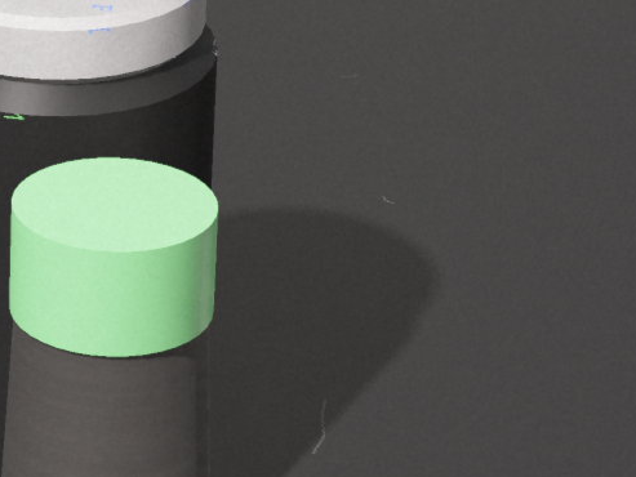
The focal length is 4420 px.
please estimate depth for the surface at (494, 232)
1145mm.

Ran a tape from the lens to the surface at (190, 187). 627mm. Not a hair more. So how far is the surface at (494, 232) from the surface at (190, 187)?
487mm.

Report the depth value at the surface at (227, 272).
1084mm.

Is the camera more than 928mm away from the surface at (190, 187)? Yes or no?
No.

